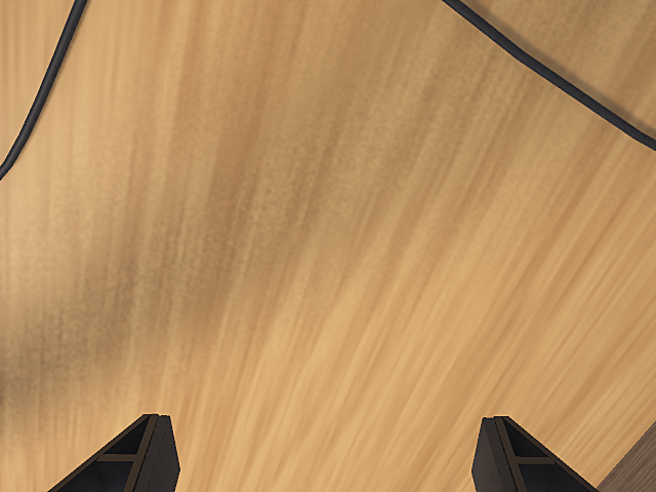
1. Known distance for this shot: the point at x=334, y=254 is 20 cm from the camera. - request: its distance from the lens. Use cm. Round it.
20 cm
